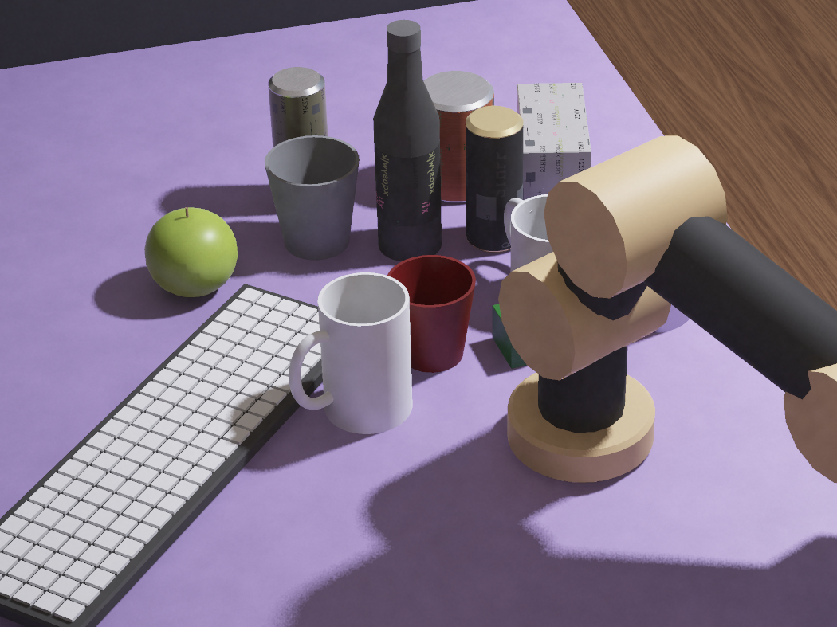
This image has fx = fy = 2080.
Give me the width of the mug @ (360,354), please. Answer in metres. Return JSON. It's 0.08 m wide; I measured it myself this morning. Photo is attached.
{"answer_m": 0.08}
